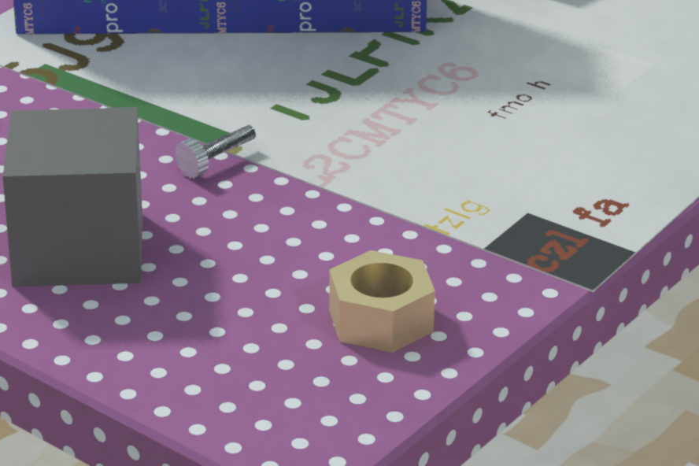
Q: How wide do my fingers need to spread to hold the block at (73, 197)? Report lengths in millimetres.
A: roughly 46 millimeters
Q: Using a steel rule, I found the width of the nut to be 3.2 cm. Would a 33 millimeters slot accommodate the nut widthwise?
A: Yes
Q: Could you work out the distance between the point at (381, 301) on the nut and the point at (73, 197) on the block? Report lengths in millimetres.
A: It comes to 102 millimeters.
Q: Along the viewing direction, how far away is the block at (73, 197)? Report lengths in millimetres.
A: 702 millimeters from the camera.
